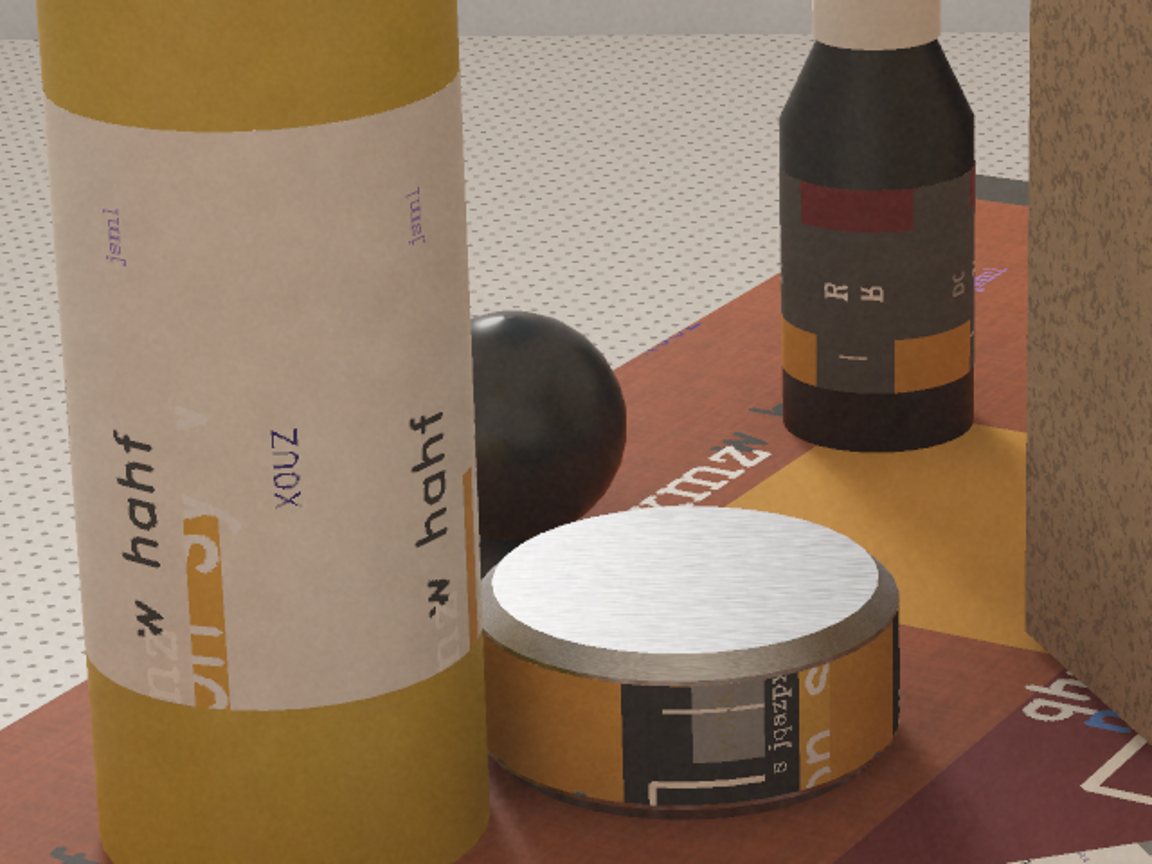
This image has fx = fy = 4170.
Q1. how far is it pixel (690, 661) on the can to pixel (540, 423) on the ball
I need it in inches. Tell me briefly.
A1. ~5.3 inches

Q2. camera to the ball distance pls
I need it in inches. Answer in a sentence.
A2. Its depth is about 36.1 inches.

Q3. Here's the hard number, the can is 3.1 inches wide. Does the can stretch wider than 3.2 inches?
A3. No

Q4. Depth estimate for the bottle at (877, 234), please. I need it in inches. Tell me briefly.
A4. Depth: 37 inches.

